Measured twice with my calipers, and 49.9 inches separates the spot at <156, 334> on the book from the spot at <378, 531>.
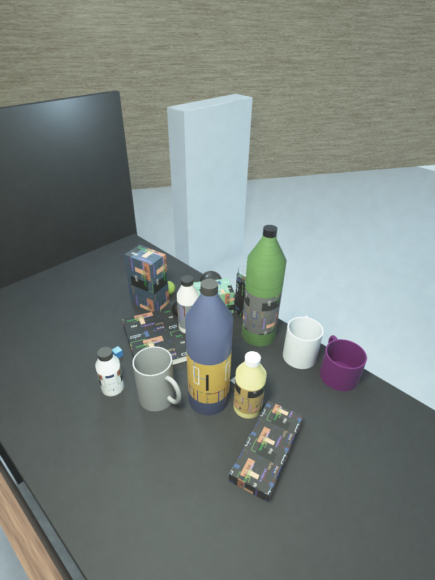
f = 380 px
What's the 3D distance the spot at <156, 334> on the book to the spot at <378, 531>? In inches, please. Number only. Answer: 49.9
